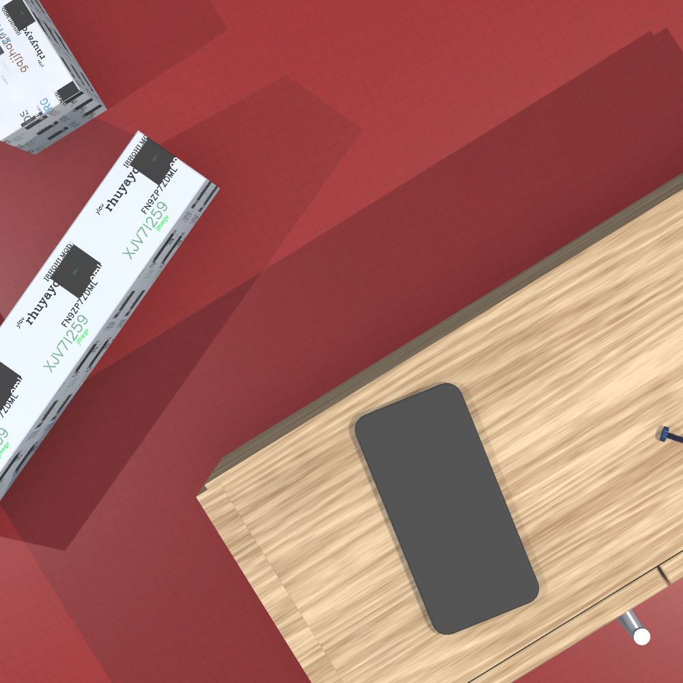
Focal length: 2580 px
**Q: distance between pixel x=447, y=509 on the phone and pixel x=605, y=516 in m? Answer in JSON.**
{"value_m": 0.1}

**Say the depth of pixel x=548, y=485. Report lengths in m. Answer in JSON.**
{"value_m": 1.6}

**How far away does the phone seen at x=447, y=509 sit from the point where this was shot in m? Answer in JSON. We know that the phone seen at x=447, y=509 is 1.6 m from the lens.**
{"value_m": 1.6}

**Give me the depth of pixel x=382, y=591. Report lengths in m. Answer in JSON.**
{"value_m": 1.6}

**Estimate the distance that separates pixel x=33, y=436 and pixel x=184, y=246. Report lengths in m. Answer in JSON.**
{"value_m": 0.2}

